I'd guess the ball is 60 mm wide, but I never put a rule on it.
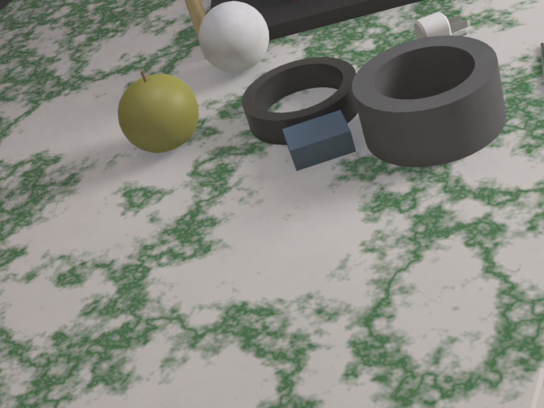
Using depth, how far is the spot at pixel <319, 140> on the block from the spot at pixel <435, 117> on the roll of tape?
98 mm
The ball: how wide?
64 mm
